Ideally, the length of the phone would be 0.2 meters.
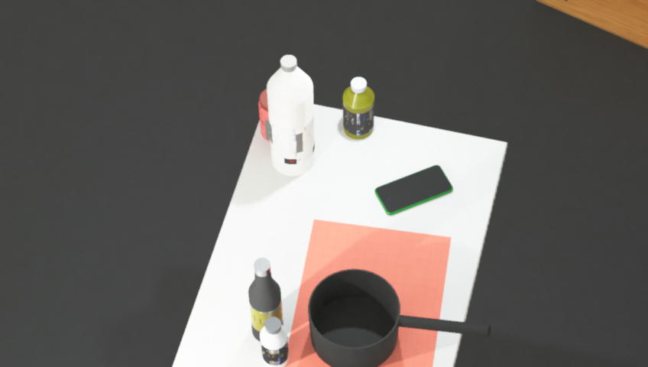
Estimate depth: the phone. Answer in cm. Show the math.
Real size ~ 14.5 cm
Endpoints: (380, 202), (446, 177)
Apparent size = sqrt((446 - 380)**2 + (202 - 177)**2) = 71 px
Focal length ~ 1610 px
Depth = focal length * real size / apparent size = 1610 * 14.5 / 71 = 328.8 cm
